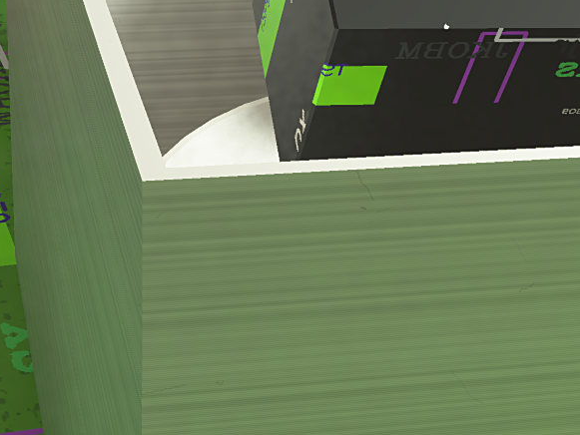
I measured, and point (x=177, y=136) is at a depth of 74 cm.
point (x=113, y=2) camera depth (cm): 70.8
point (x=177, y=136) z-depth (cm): 74
